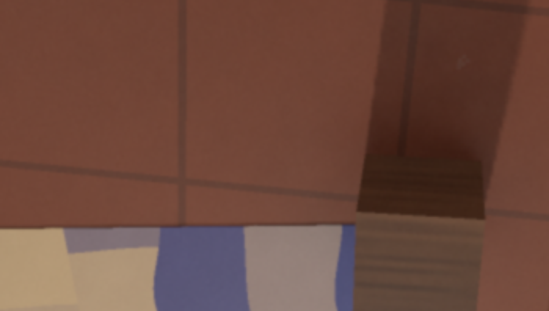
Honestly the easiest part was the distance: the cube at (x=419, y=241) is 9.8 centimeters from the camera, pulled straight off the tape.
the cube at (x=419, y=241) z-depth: 9.8 centimeters
